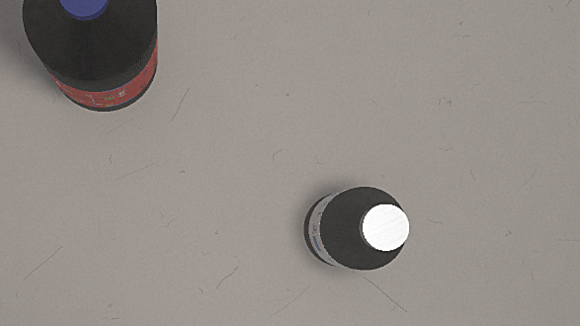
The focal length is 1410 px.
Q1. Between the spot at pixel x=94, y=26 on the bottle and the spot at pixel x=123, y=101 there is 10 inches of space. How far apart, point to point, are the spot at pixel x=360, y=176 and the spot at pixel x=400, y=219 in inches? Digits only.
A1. 10.2

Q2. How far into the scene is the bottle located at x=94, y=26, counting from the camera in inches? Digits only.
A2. 37.4

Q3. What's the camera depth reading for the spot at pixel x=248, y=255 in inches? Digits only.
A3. 49.8

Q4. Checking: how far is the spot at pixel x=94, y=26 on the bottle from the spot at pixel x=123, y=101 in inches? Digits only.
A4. 10

